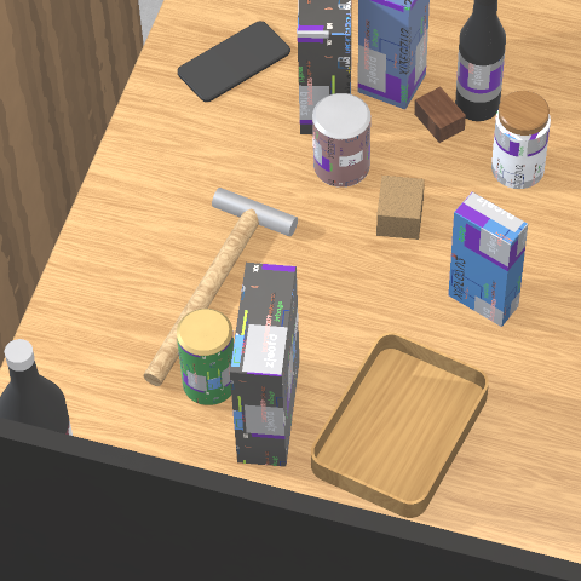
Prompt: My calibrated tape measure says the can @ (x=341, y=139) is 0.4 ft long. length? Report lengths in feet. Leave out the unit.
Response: 0.4

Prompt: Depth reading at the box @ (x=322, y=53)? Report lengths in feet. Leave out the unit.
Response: 8.9

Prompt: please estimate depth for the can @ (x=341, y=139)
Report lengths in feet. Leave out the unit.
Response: 8.9

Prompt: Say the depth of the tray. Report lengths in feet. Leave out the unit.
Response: 8.5

